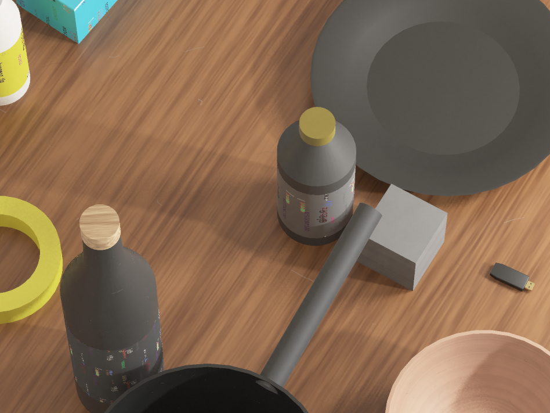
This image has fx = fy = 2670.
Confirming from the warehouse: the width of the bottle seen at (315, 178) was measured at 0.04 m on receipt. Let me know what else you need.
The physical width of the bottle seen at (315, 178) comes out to 0.04 m.
